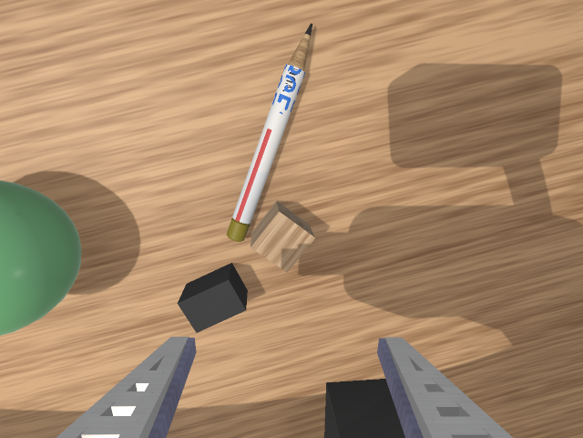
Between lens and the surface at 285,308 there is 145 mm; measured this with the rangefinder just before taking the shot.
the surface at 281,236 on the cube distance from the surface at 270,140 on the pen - 34 mm
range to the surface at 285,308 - 145 mm
